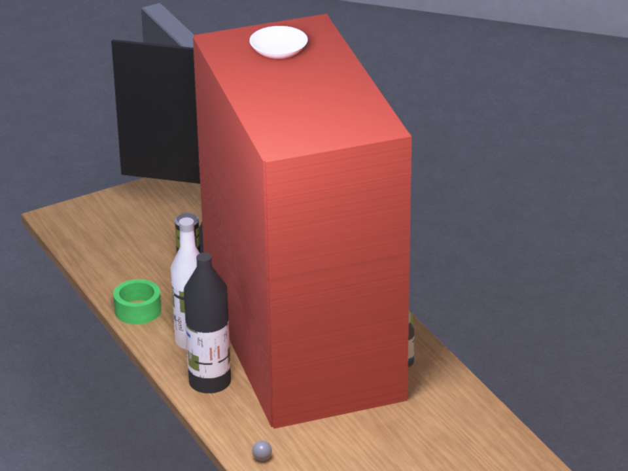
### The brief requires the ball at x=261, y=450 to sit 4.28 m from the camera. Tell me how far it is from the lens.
4.13 m or so.

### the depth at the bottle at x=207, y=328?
The bottle at x=207, y=328 sits about 4.24 m away.

